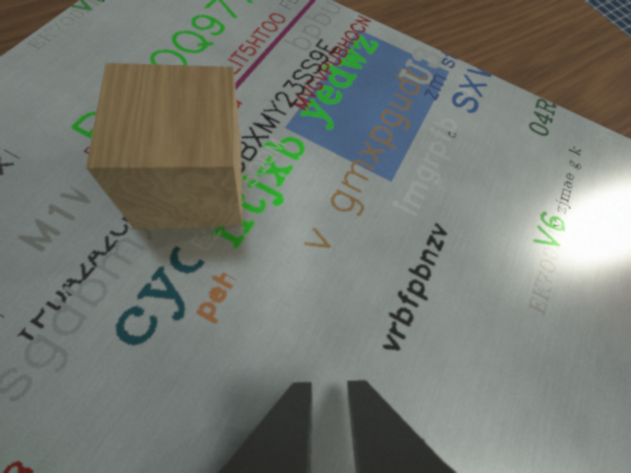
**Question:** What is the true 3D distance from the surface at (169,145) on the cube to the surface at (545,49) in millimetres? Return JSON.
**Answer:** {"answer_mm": 236}

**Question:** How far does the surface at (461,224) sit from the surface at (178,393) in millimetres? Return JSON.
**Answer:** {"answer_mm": 135}

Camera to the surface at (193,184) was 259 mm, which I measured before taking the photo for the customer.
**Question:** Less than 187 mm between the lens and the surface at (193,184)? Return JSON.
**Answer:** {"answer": false}

